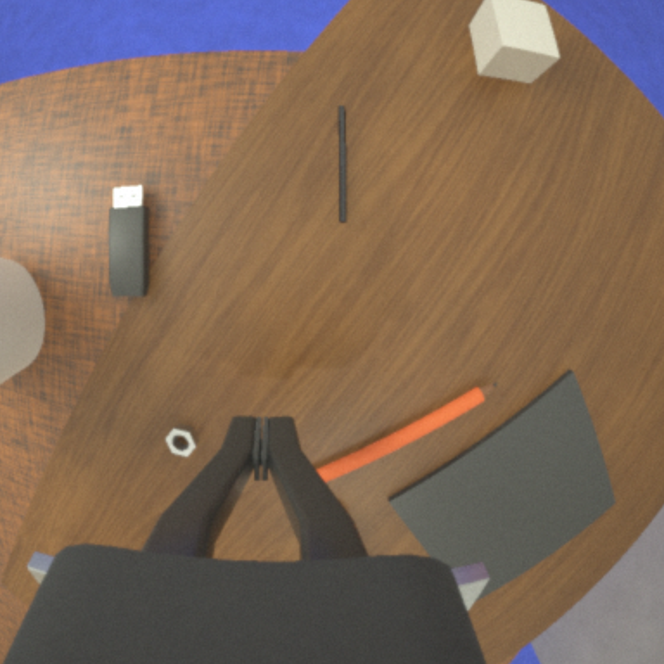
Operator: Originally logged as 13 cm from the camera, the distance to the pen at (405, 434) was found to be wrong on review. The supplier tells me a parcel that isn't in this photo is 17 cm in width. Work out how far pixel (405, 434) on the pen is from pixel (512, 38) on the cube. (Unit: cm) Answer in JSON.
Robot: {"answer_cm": 17.3}
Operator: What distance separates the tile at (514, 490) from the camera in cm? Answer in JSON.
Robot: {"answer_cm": 17.5}
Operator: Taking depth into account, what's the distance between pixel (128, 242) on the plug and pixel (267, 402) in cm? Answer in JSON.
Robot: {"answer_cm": 9.2}
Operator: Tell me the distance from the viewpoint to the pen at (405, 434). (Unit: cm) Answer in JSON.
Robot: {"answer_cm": 16.4}
